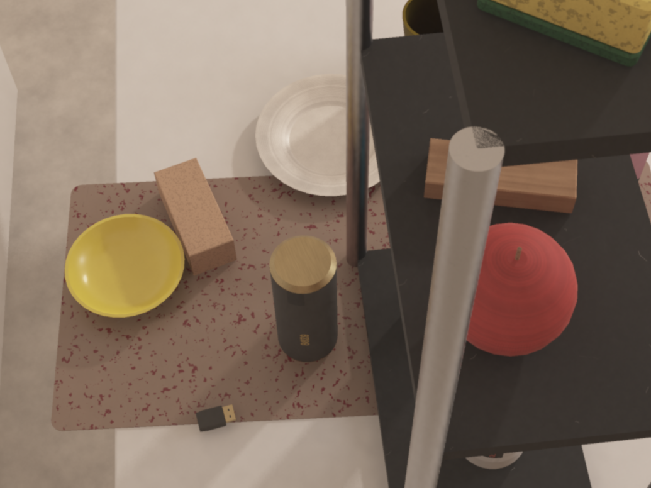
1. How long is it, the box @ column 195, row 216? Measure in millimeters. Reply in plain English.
I make the box @ column 195, row 216 about 106 mm.
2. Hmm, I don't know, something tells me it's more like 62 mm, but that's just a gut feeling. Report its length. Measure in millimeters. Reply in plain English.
It's 106 mm long.
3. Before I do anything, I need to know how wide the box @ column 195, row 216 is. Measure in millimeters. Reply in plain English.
It measures about 44 mm.
